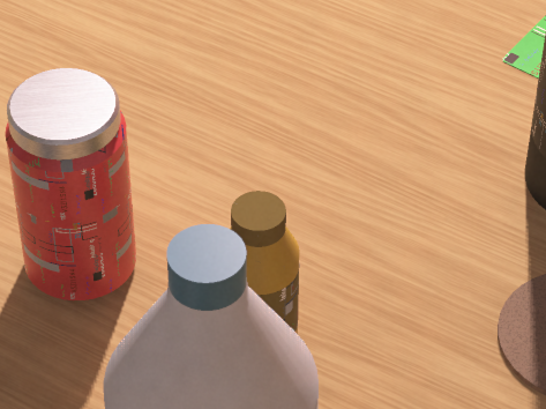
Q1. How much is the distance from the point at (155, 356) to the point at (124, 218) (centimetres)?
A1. 34.8

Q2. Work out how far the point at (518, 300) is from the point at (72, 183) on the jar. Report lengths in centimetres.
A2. 27.7

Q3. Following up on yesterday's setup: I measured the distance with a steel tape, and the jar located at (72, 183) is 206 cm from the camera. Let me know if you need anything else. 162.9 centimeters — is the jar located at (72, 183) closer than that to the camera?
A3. no

